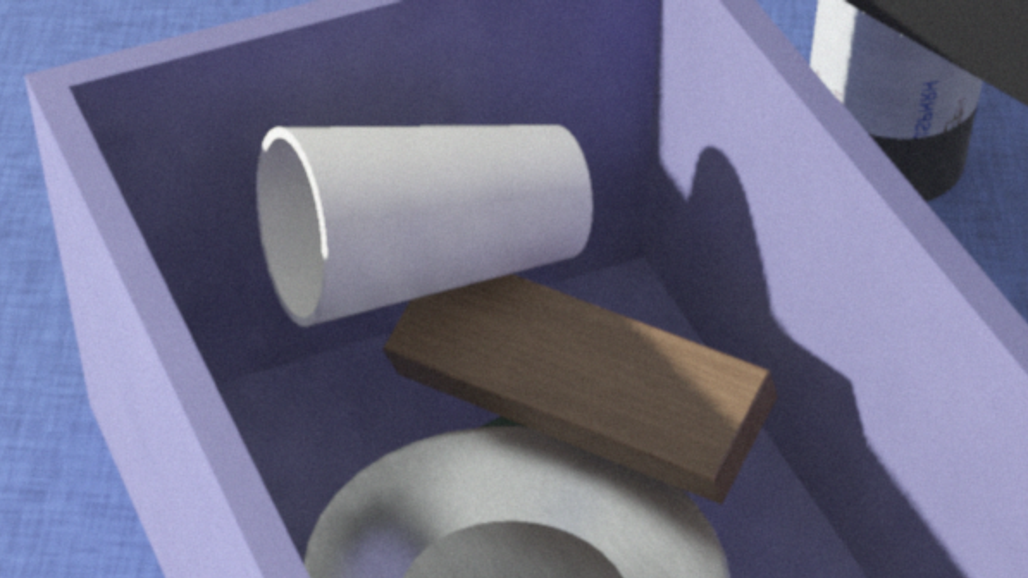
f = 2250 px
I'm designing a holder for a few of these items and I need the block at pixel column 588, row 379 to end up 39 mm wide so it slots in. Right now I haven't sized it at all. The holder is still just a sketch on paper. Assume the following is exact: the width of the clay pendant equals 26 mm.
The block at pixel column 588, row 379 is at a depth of 824 mm.
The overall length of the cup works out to 123 mm.
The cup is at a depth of 793 mm.
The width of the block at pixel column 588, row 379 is 50 mm.
